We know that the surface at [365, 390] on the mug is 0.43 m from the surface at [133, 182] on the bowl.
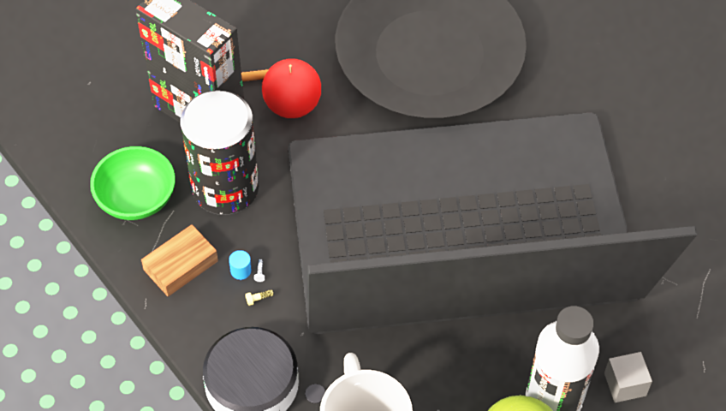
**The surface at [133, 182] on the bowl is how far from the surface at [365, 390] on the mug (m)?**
Straight line: 0.43m.

